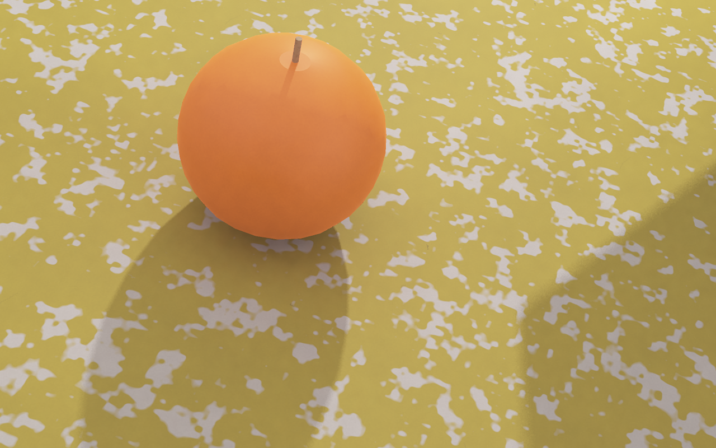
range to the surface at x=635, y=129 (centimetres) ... 53.2
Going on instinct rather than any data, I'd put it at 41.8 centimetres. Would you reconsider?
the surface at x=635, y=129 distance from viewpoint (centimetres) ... 53.2
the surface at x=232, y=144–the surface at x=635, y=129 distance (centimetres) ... 22.8
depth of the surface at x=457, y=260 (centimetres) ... 45.1
